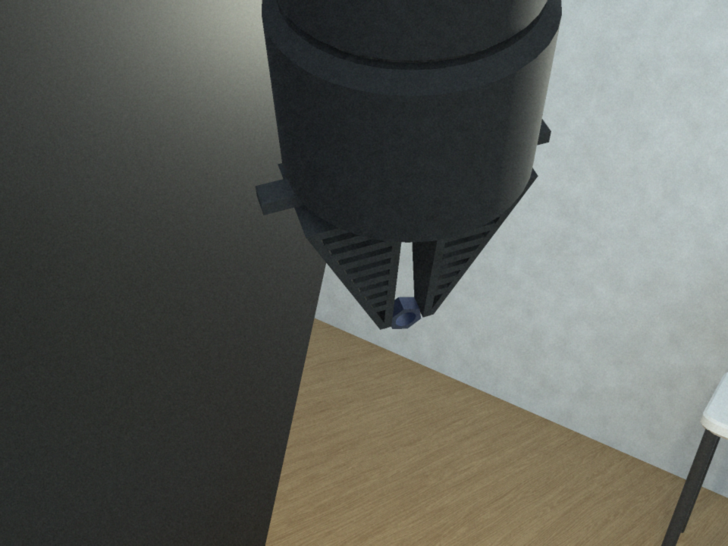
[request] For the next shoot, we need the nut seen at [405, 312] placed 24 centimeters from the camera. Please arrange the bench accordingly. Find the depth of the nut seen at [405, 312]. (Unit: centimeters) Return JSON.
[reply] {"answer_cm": 33.4}
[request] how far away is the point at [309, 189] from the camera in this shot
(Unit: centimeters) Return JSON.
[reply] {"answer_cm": 24.3}
